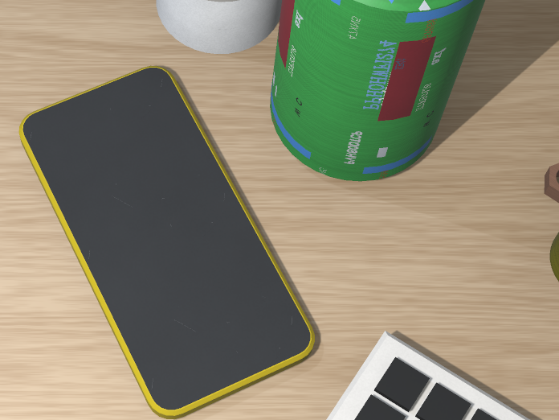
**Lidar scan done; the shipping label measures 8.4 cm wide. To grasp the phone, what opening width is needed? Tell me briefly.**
Maybe 7.5 cm.

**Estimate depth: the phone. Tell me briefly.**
Maybe 52.1 cm.

